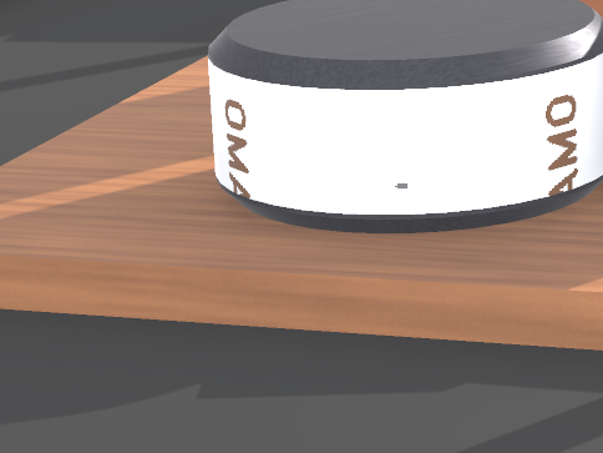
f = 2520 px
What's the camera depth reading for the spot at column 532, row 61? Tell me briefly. The spot at column 532, row 61 sits about 49.1 centimeters away.
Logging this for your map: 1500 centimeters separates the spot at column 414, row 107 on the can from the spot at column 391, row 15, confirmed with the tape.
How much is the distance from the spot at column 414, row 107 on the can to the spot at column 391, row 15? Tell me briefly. About 4.9 centimeters, going by the photo. Is 1500 centimeters a typo?
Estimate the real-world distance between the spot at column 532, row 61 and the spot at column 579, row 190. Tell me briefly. Straight line: 3 centimeters.
